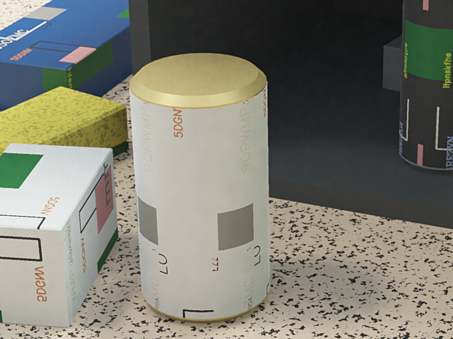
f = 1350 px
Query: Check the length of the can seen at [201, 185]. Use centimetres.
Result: roughly 13.4 cm
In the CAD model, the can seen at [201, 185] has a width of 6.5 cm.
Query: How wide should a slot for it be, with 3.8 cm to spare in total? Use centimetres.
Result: 10.3 cm
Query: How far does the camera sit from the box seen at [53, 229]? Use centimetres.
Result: roughly 65 cm
